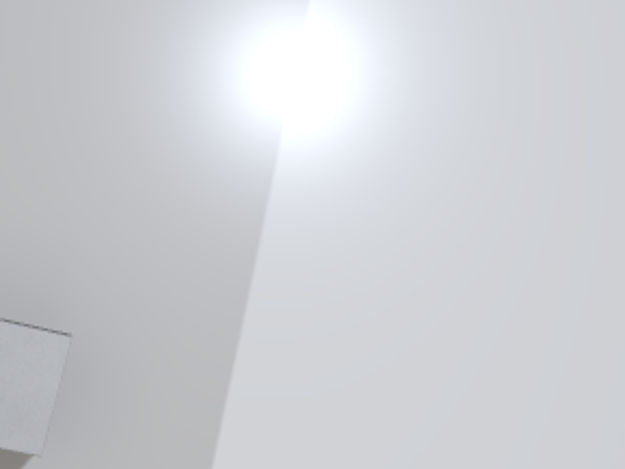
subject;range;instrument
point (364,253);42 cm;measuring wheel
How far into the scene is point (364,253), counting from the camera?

42 cm.

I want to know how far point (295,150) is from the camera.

41.6 cm.

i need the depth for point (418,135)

42.8 cm.

